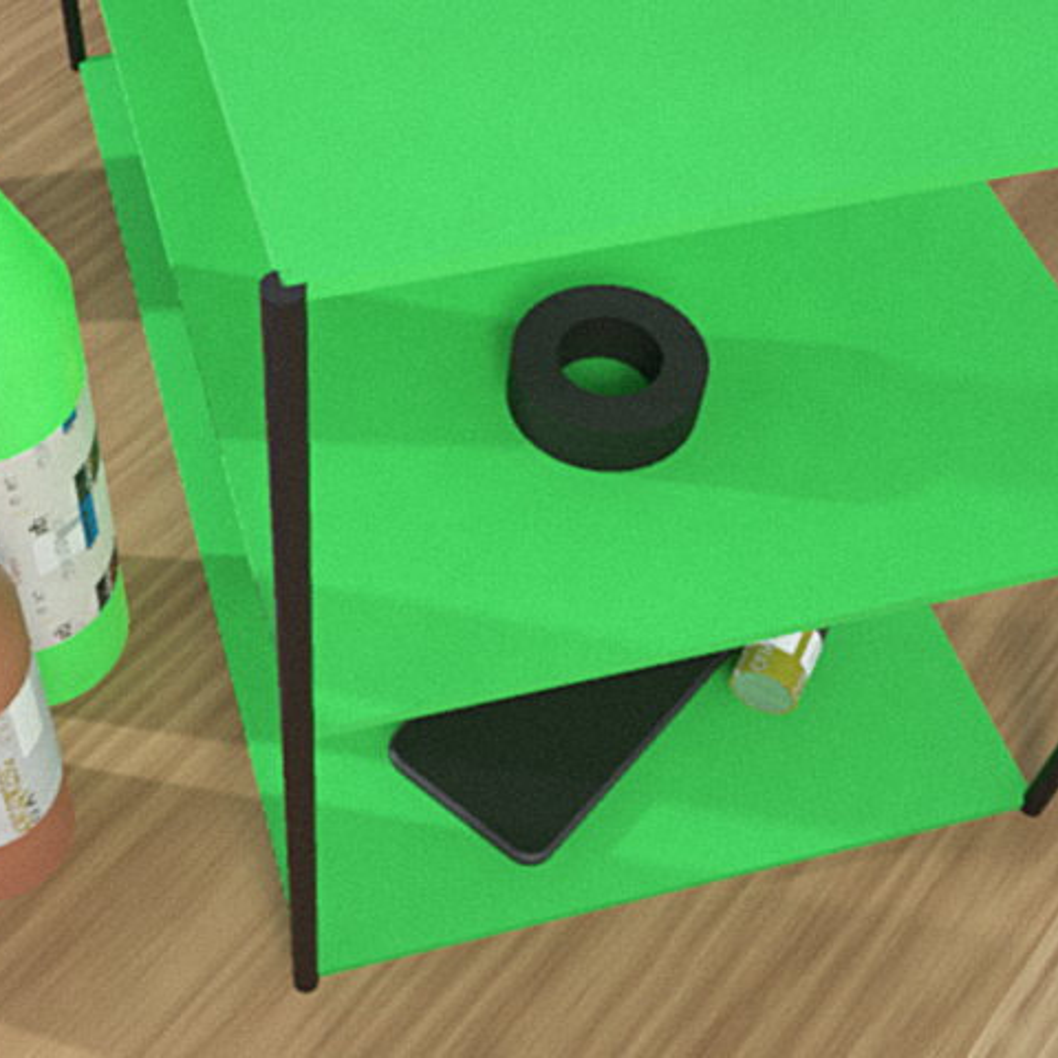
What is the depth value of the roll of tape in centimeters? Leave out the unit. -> 53.2
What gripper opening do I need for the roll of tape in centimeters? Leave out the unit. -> 5.9
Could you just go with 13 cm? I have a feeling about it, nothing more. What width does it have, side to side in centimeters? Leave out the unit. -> 5.9
